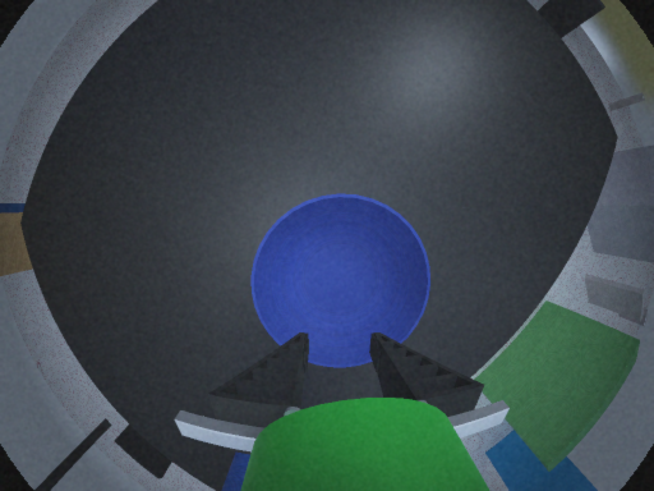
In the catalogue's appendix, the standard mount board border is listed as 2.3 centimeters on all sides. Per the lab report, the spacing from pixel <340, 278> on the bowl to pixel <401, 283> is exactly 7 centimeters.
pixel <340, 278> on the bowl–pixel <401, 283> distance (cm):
7
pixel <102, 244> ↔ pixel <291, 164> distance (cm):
34
